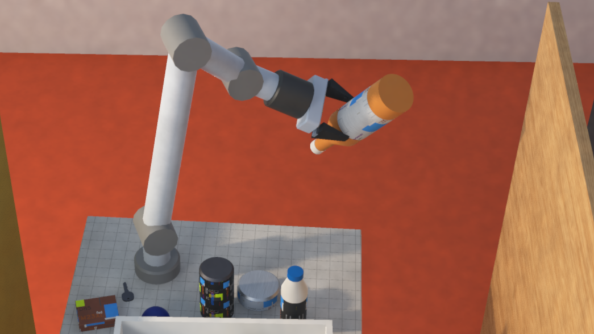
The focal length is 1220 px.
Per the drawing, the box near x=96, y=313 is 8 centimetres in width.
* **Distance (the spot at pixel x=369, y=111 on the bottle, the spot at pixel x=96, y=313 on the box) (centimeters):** 66
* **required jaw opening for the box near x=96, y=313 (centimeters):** 8
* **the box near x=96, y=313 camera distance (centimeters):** 241
